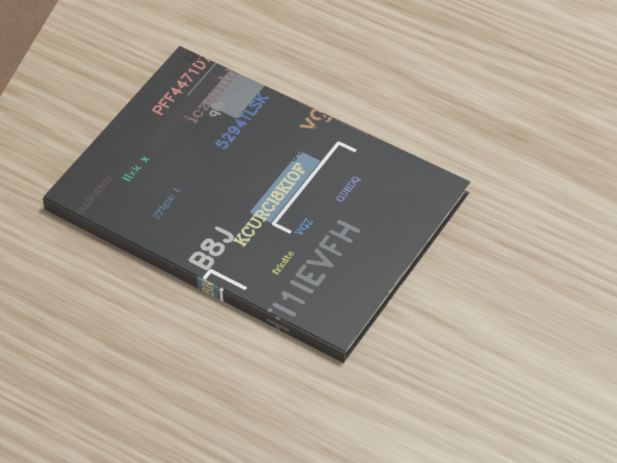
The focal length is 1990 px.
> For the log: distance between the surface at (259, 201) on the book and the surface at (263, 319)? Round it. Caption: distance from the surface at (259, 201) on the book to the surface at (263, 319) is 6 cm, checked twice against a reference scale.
6 cm
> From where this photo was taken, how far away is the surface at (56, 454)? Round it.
82 cm
